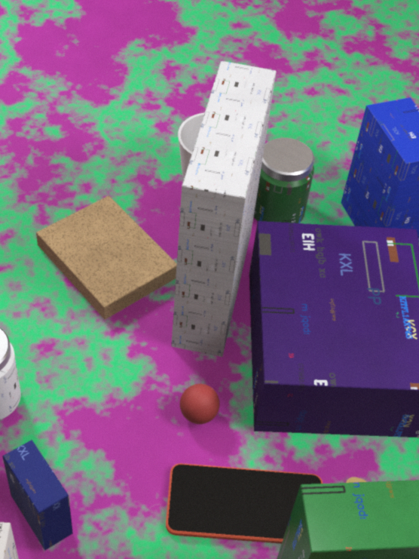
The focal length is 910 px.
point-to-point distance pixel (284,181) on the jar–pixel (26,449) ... 17.9 inches
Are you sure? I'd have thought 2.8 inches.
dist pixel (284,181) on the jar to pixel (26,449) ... 17.9 inches
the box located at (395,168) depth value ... 41 inches
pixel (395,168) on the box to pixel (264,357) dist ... 11.2 inches
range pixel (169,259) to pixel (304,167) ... 7.7 inches
